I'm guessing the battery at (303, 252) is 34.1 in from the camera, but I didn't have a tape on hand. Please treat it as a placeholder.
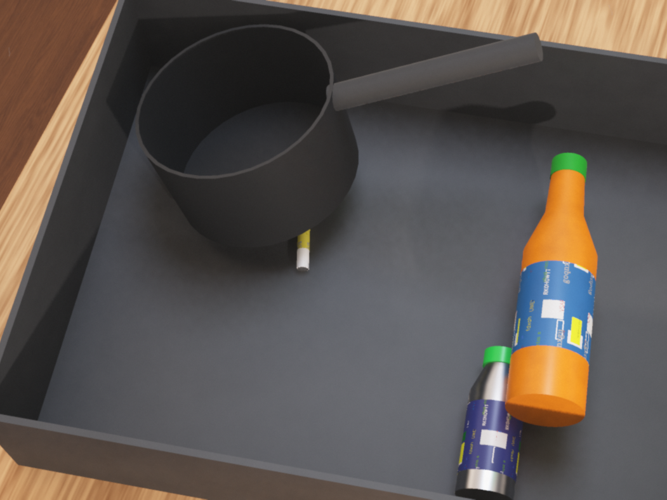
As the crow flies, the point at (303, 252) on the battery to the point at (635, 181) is 12.1 in.
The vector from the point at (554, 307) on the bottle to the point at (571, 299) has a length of 0.6 in.
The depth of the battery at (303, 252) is 38.9 in.
